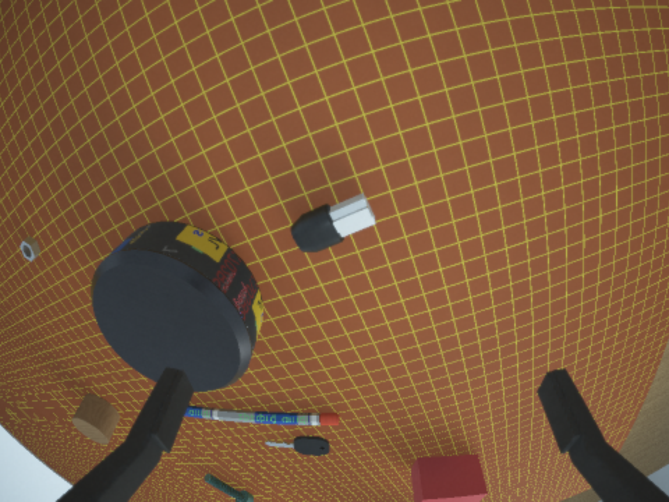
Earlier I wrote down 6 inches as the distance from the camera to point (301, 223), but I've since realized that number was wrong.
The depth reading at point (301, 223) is 5 inches.
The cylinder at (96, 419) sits 9 inches from the camera.
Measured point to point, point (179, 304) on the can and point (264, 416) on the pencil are 5 inches apart.
